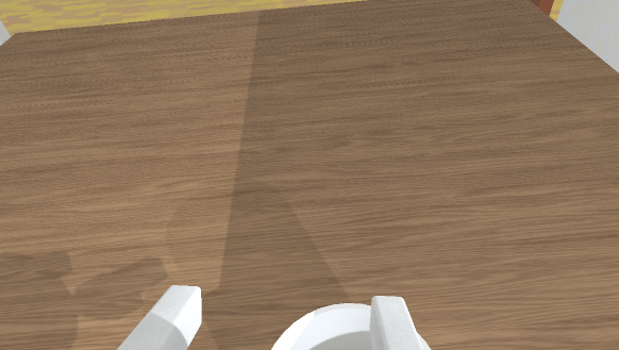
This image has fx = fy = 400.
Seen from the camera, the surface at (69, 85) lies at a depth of 60 cm.
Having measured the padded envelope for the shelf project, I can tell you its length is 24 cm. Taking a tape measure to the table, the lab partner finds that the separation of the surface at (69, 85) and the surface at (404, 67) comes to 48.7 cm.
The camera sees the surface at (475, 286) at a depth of 30.3 cm.
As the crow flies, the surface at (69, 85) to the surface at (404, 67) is 48.7 cm.
